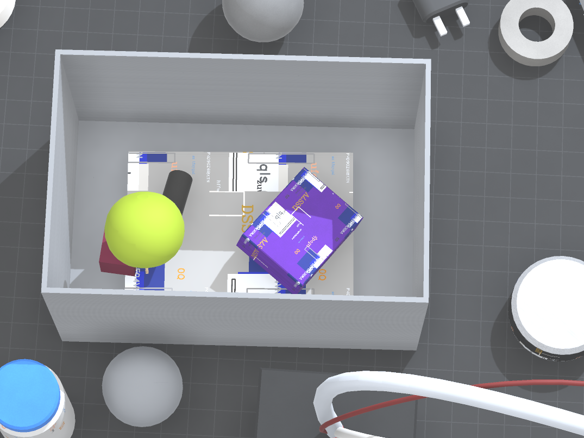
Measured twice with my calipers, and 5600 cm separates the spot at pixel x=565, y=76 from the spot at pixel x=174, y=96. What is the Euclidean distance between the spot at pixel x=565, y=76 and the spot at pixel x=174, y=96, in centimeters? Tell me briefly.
5600 cm can't be right. It looks like about 35 cm.
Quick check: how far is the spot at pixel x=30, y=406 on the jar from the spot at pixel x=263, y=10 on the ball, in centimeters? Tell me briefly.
Around 40 cm, point to point.
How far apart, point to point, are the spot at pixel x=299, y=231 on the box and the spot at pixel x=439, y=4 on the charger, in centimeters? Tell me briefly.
Around 25 cm.
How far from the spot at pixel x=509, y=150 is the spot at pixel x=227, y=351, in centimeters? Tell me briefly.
That's roughly 30 cm.
